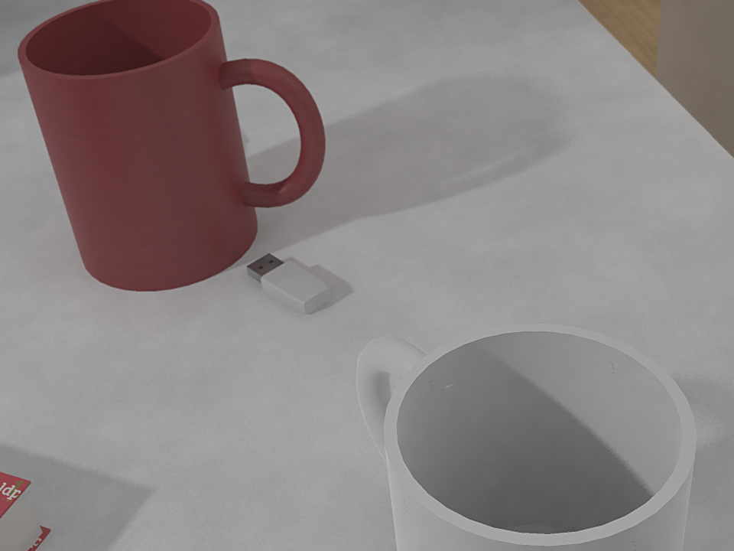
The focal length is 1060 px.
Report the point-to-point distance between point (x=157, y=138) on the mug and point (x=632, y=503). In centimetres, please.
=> 21.3 centimetres
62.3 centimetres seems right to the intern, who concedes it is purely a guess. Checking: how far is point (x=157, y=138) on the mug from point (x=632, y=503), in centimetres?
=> 21.3 centimetres
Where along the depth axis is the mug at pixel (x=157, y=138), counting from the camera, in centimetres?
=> 38.7 centimetres
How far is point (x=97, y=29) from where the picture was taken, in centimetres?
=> 43.2 centimetres
